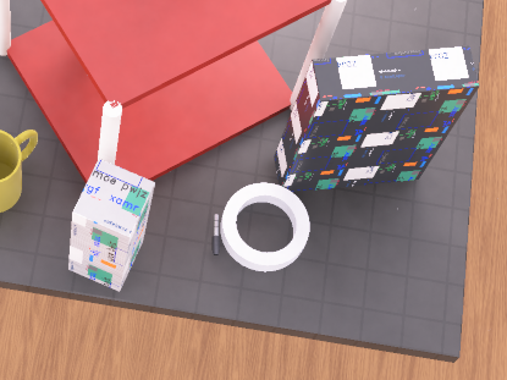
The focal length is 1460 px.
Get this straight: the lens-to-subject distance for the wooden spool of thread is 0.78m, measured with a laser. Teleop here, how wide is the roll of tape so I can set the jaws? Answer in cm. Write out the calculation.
Depth: about 180.9 cm
Opposite edges: (226, 208), (303, 246)
Apparent size = sqrt((303 - 226)^2 + (246 - 208)^2) = 86 px
Actual size = depth * apparent size / focal length = 180.9 * 86 / 1460 = 10.7 cm
